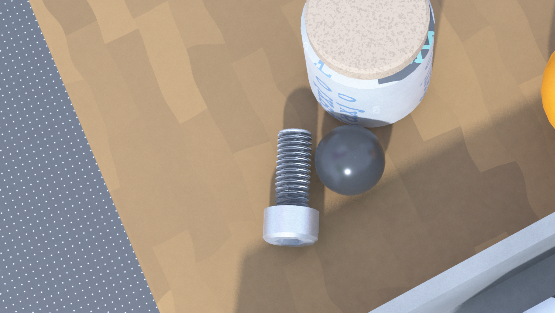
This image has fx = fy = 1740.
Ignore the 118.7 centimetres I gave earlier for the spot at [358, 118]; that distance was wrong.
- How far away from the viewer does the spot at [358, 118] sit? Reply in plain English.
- Close to 97.8 centimetres.
